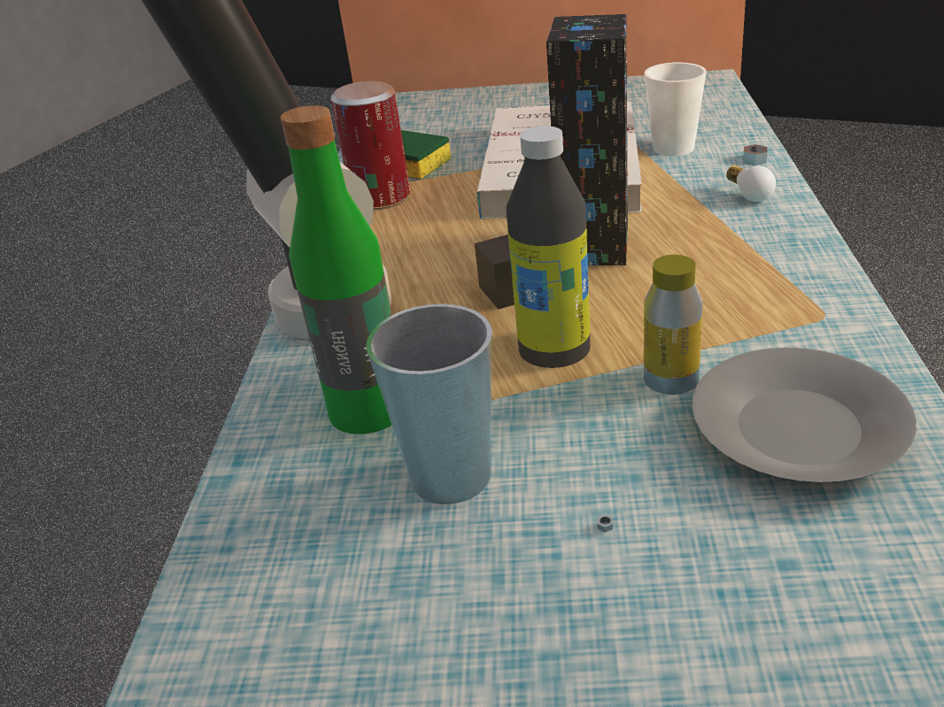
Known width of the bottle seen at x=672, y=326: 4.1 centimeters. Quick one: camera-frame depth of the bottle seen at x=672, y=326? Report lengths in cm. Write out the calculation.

True span: about 4.1 cm (as stated)
Opposite edges: (644, 324), (701, 324)
Apparent span = 701 - 644 = 57 px
Focal length: about 900 px
Distance from the camera = focal length * true span / apparent span = 900 * 4.1 / 57 = 64.7 cm
